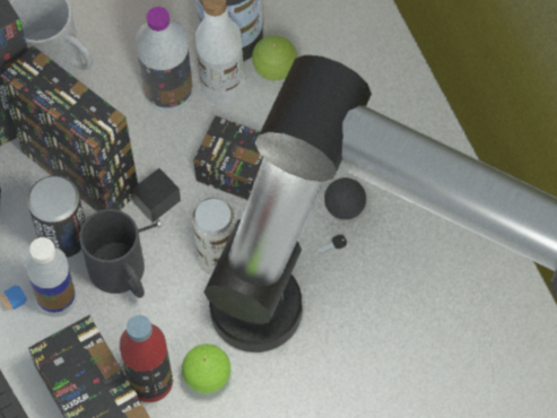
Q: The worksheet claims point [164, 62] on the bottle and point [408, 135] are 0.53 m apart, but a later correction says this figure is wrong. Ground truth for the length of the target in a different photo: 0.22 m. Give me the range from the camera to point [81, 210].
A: Approx. 2.83 m
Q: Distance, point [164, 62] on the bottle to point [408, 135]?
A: Approx. 0.66 m
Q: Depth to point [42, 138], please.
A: Approx. 2.85 m
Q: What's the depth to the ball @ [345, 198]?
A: Approx. 2.86 m
